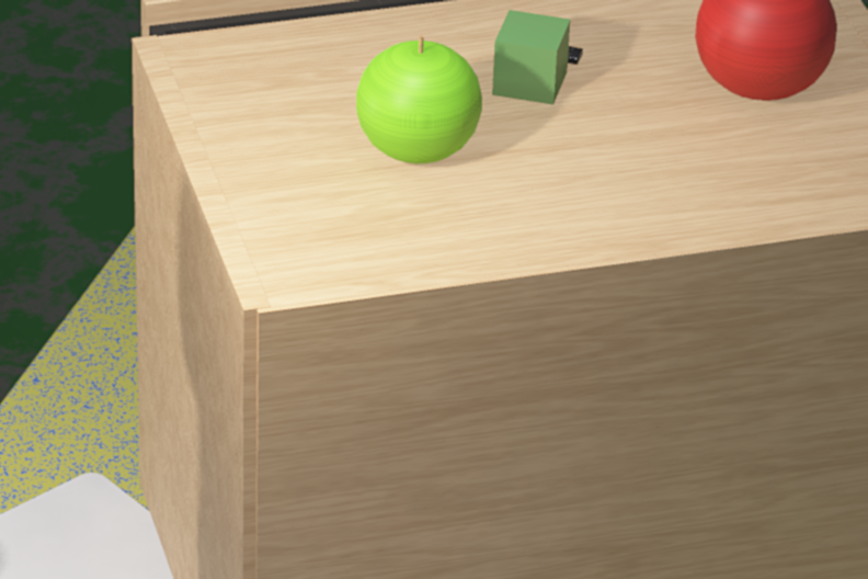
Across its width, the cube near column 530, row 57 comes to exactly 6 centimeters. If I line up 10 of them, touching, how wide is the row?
60 centimeters
